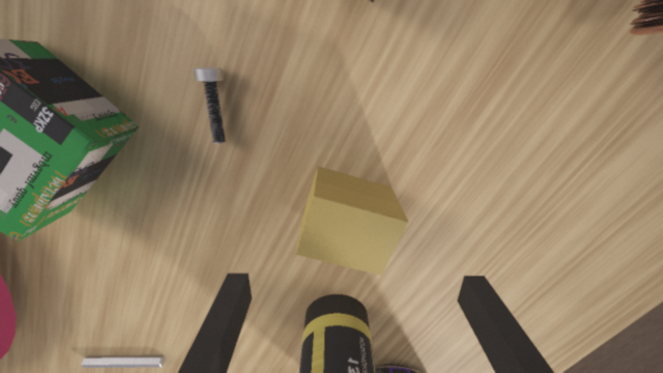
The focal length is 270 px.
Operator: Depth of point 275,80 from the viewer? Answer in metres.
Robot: Around 0.118 meters
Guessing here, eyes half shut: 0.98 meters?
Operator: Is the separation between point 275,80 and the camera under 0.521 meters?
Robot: Yep
